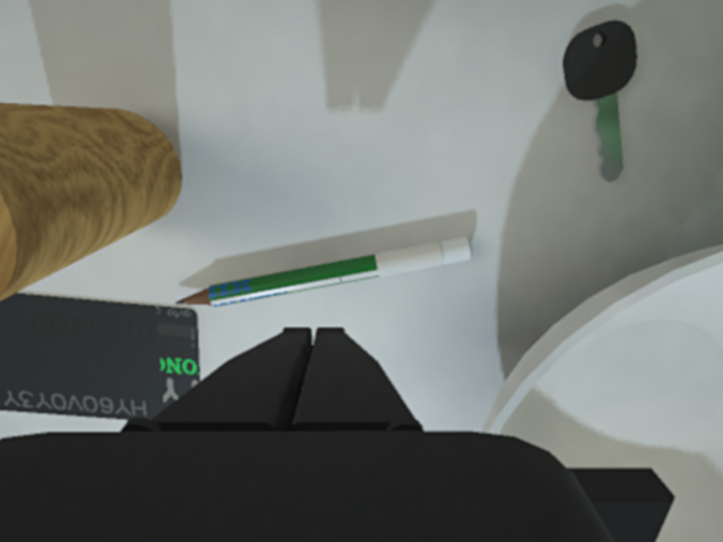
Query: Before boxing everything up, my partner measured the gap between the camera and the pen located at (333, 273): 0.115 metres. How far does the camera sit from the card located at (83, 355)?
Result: Depth: 0.13 metres.
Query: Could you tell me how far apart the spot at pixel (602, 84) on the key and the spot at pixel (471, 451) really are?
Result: Straight line: 0.106 metres.
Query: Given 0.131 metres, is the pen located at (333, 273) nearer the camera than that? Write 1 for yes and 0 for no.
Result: 1
